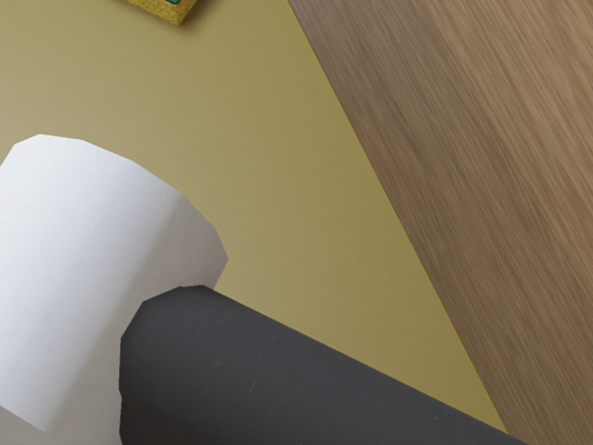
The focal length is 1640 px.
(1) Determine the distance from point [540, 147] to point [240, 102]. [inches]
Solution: 11.4 inches.
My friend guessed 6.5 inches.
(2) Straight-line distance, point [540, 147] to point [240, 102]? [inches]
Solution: 11.4 inches.
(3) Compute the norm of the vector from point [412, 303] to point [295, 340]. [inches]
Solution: 28.2 inches.
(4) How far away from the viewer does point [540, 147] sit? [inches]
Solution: 59.7 inches.
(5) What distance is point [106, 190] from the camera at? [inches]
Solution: 24.6 inches.
